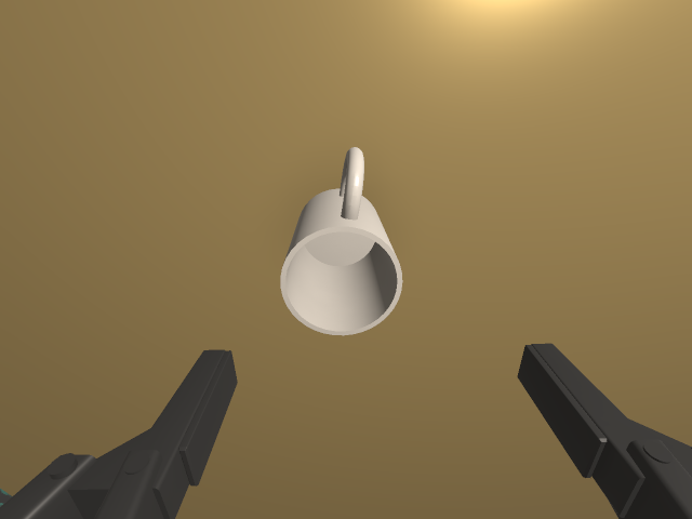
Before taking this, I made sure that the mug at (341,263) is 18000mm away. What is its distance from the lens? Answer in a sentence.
Roughly 291mm. The 18000mm figure must have the wrong number or unit.

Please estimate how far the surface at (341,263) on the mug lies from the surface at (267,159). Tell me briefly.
Roughly 103mm.

